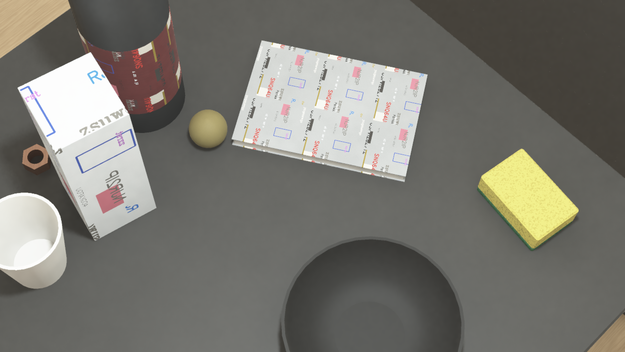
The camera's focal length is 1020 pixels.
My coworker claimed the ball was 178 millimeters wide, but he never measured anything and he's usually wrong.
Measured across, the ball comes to 39 millimeters.
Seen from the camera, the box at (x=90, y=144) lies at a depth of 871 millimeters.
